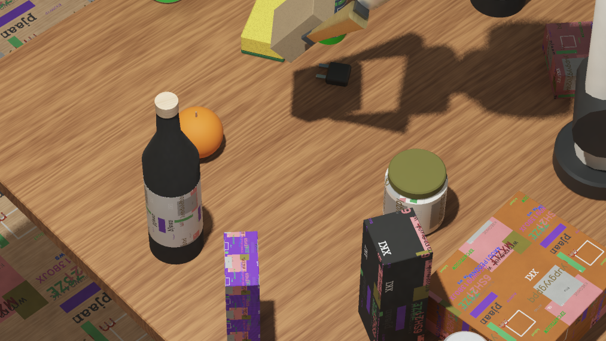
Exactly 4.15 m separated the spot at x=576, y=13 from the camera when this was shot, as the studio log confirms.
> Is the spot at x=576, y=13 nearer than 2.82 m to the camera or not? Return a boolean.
false
